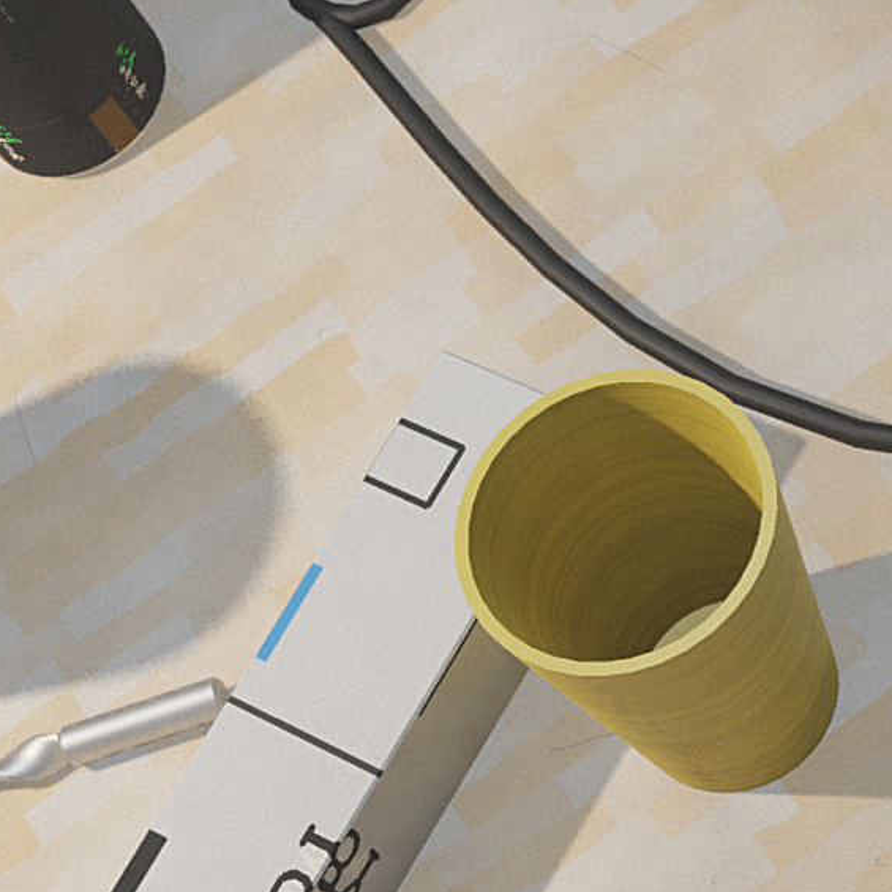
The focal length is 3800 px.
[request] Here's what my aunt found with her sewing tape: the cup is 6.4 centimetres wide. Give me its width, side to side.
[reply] 6.4 centimetres
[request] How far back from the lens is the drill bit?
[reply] 88.7 centimetres
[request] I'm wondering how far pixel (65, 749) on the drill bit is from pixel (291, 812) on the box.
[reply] 8 centimetres
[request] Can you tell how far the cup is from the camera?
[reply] 83.3 centimetres
